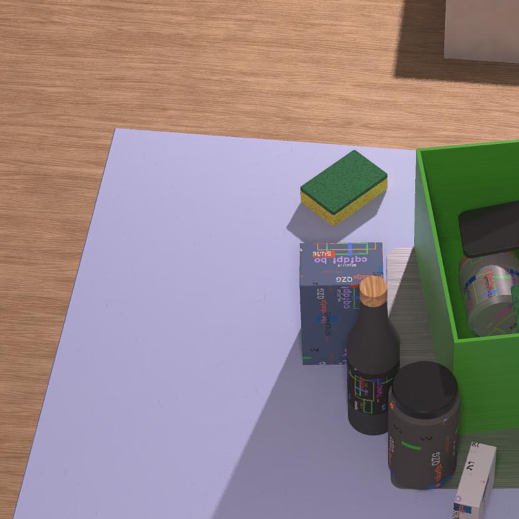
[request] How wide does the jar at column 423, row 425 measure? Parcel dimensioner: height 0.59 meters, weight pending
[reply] 0.08 meters
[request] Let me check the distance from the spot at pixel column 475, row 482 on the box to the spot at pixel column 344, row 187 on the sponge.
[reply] 0.51 meters
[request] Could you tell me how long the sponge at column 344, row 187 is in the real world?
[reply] 0.1 meters
